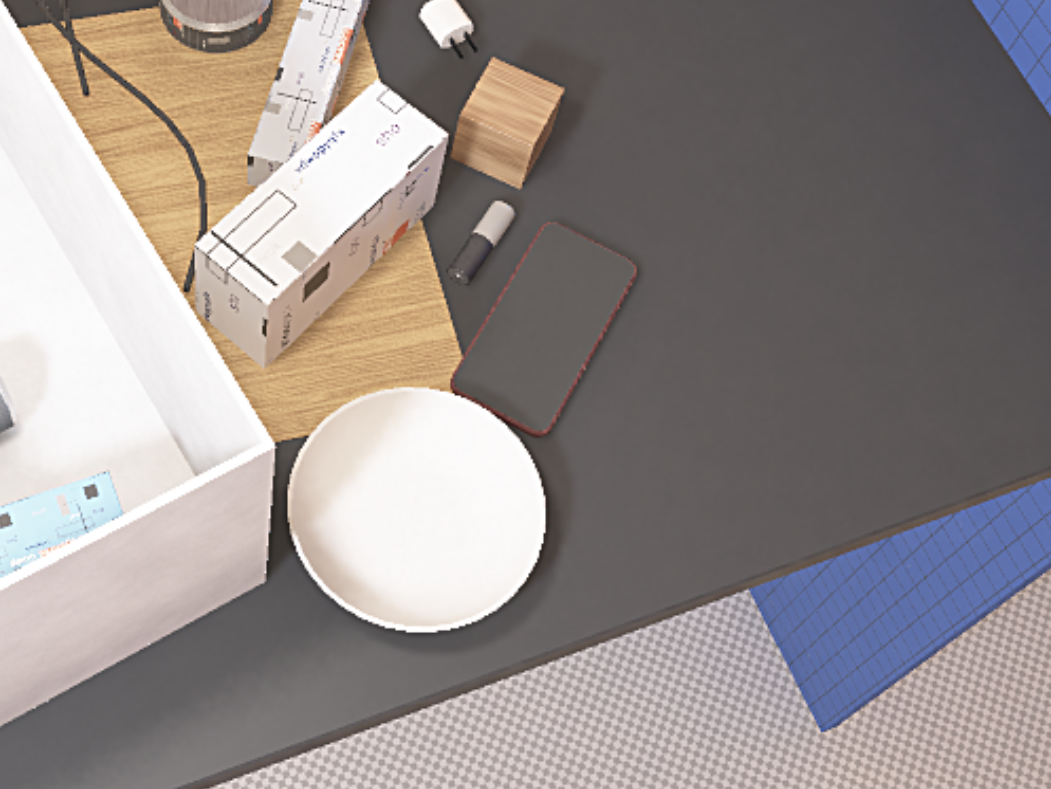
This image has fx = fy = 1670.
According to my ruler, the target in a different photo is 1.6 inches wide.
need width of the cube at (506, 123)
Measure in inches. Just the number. 2.3
